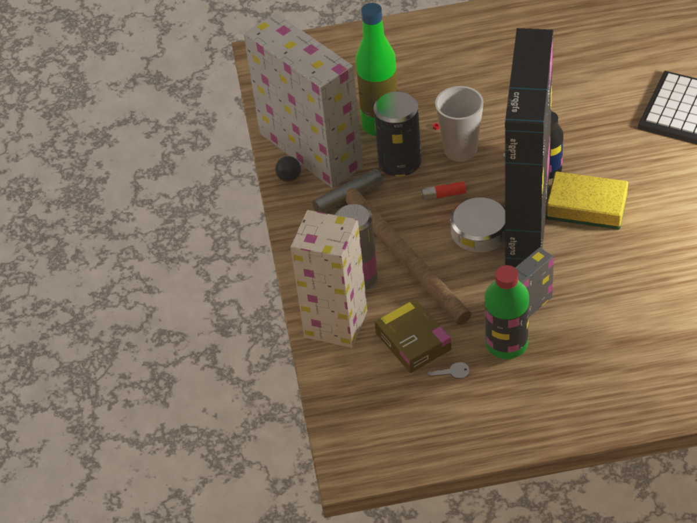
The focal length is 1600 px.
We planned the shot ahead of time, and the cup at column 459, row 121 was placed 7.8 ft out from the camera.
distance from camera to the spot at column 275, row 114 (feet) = 8
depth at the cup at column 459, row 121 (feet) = 7.8
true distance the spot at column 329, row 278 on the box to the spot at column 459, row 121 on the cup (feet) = 1.3
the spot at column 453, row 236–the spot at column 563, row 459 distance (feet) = 1.3
